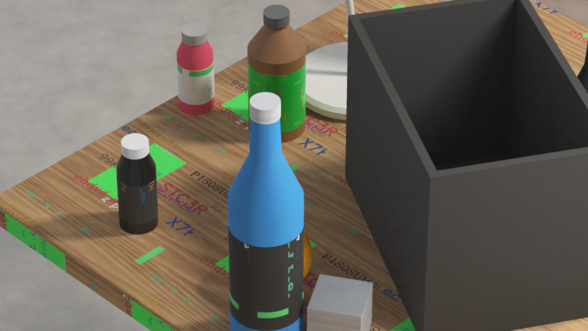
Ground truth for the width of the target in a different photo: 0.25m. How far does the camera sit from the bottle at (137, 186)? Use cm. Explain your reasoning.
Physical span ≈ 4.3 cm
Endpoints: (117, 184), (156, 183)
Span in the image = sqrt((156 - 117)^2 + (184 - 183)^2) = 39 px
Focal length ≈ 2300 px
Distance from the camera = focal length * physical span / span in the image = 2300 * 4.3 / 39 = 253.6 cm
